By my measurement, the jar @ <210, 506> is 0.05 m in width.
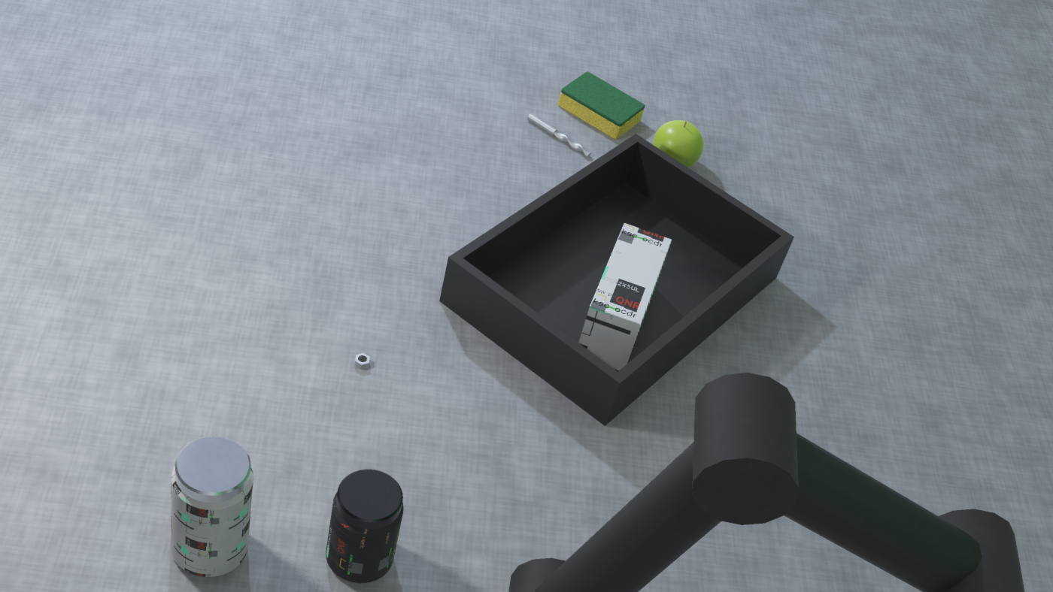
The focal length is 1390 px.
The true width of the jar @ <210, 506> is 0.05 m.
